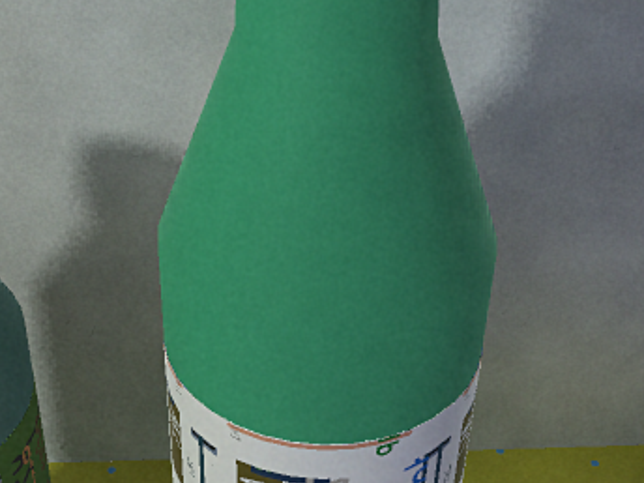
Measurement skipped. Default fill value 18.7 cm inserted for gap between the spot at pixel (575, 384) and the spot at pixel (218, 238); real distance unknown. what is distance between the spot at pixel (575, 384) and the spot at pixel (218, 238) 18.3 cm
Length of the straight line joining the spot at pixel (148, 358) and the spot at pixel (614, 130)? 13.6 cm
